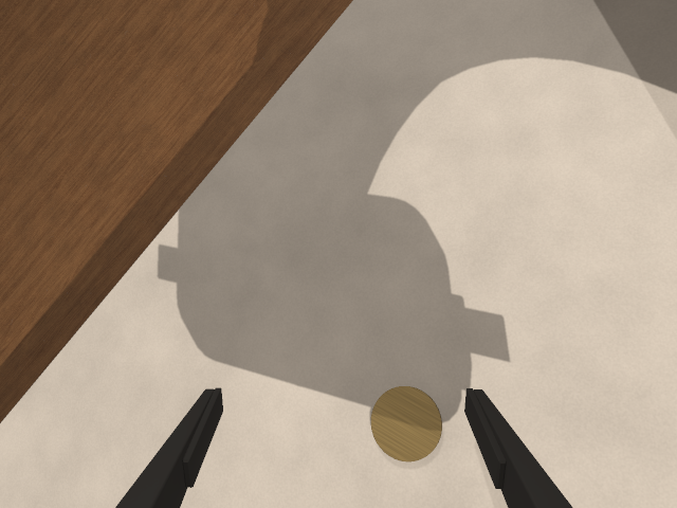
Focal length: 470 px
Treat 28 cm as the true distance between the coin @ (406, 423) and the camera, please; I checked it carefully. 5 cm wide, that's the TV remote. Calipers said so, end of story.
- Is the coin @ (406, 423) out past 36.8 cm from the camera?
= no
